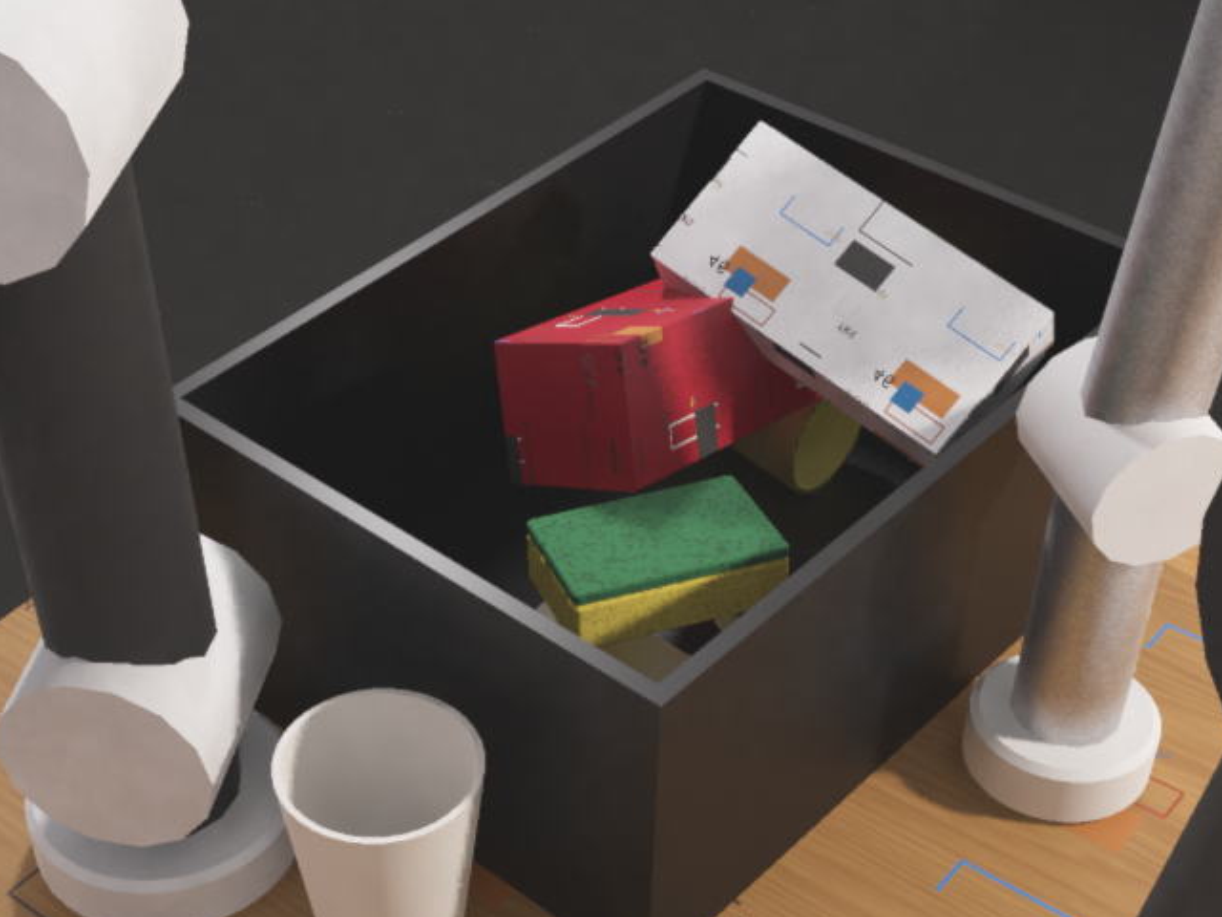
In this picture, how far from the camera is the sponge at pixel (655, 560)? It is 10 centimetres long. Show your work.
Real size = 10.0 cm (as stated)
Edges: (538, 589), (778, 533)
Apparent size = √((778 - 538)² + (589 - 533)²) = 246 px
Focal length ≈ 2140 px
Distance from the camera = focal length × real size / apparent size = 2140 × 10.0 / 246 = 87.0 cm
